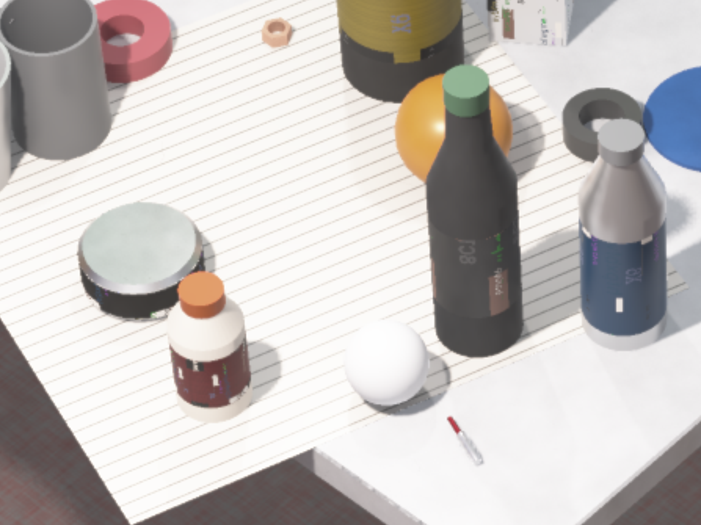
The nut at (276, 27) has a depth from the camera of 3.1 meters.
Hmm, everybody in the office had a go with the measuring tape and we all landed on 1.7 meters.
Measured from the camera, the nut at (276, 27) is 1.7 meters away.
